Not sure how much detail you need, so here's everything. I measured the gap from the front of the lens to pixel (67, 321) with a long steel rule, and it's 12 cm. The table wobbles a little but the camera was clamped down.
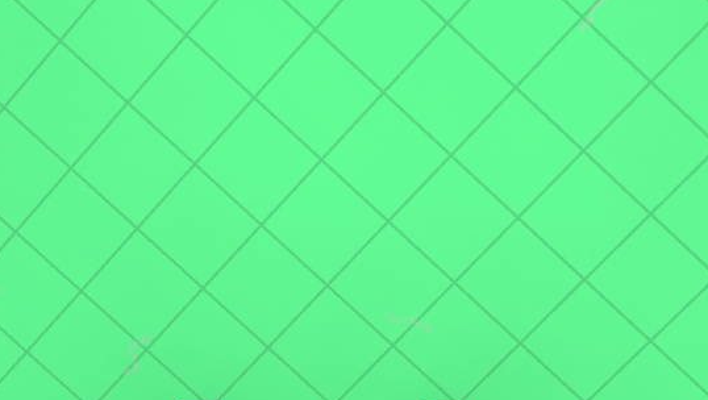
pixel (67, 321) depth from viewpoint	12 cm.
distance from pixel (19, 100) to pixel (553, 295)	9 cm.
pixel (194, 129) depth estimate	11 cm.
